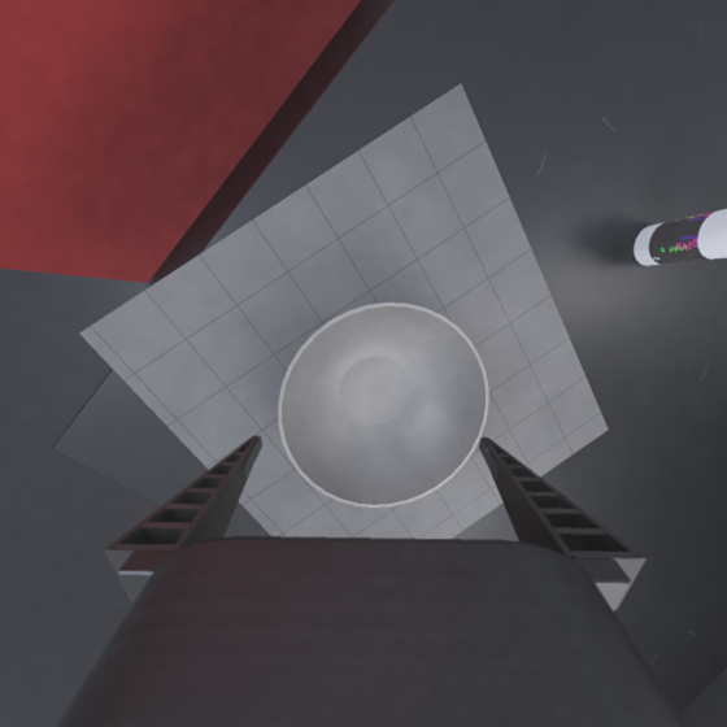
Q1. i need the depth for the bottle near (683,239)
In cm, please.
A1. Somewhere near 28.8 cm.

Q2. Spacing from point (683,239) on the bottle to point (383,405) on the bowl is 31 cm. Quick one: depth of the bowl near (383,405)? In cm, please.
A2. The camera is 29.4 cm from the bowl near (383,405).

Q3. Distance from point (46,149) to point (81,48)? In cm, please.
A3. Straight line: 12.6 cm.

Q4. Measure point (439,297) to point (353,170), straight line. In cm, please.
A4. 13.3 cm

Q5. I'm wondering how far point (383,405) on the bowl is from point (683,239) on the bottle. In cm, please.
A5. Based on your figure, 31 cm.

